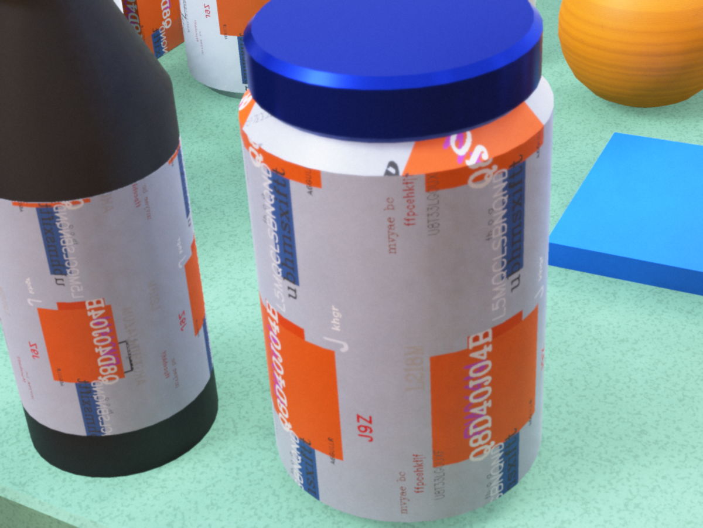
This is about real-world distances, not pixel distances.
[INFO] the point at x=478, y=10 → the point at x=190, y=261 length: 10 cm
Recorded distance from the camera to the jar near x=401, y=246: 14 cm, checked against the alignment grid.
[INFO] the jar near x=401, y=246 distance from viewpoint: 14 cm
